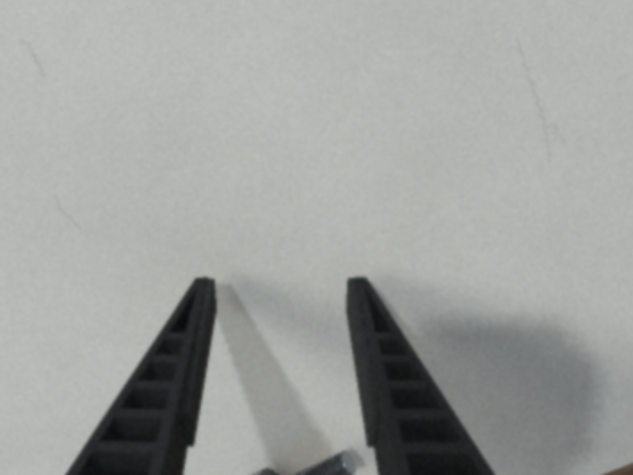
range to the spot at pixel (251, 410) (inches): 5.1
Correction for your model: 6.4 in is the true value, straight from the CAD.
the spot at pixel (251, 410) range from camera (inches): 6.4
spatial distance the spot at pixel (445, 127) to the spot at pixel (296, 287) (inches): 2.2
